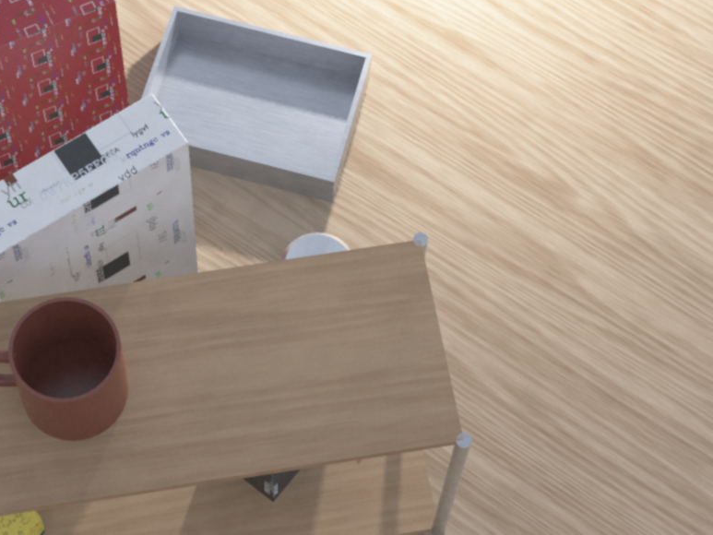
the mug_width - 11cm
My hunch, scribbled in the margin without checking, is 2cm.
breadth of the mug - 11cm
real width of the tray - 20cm
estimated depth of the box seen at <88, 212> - 156cm
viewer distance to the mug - 154cm
